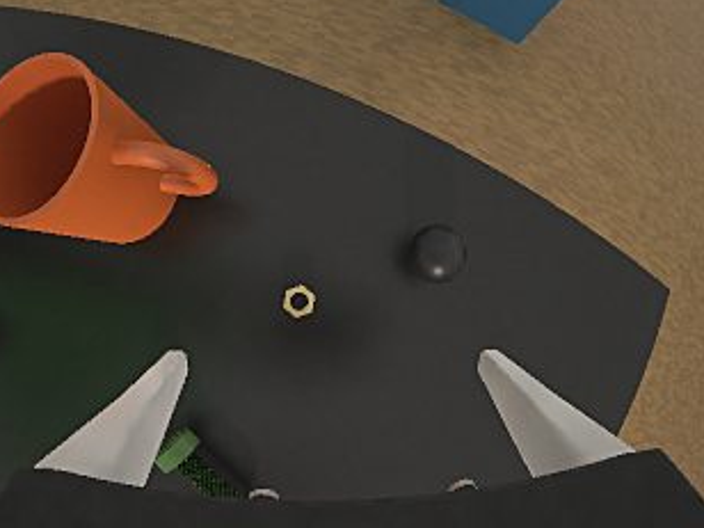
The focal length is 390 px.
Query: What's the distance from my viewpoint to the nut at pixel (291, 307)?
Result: 21.6 centimeters
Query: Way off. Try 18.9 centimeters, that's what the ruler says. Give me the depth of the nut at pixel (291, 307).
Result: 18.9 centimeters
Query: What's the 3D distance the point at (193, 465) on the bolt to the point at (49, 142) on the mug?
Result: 17.9 centimeters
